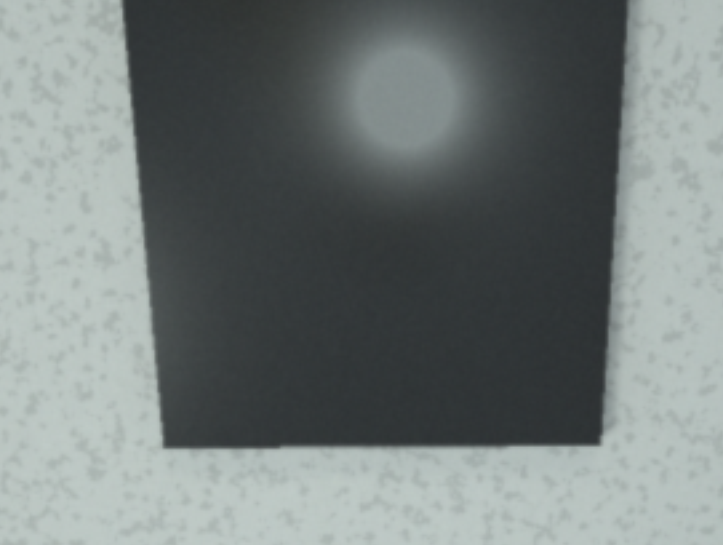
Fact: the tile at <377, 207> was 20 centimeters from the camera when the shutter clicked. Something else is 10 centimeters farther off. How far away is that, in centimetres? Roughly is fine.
30
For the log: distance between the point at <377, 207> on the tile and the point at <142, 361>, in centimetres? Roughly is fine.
7
